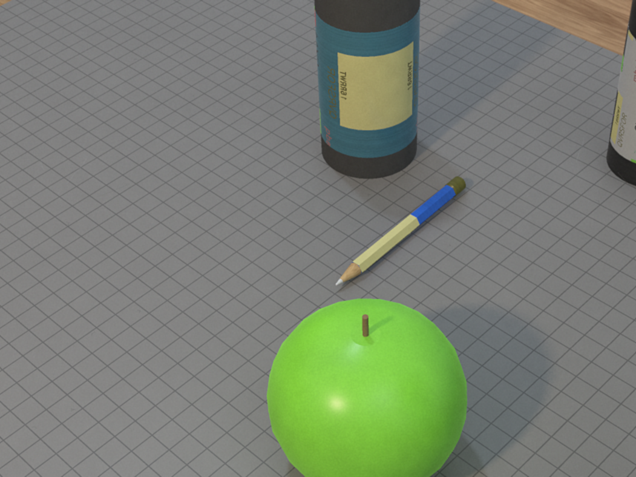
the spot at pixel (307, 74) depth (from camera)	712 mm
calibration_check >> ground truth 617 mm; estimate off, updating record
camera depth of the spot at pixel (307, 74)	617 mm
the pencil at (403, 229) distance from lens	514 mm
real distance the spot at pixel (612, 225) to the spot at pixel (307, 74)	188 mm
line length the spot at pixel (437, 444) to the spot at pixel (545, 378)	86 mm
